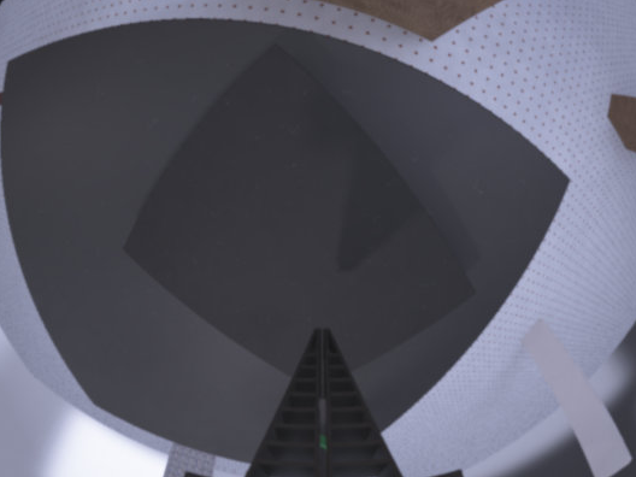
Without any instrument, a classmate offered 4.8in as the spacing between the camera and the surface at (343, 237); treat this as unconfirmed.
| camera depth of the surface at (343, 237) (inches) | 5.9 |
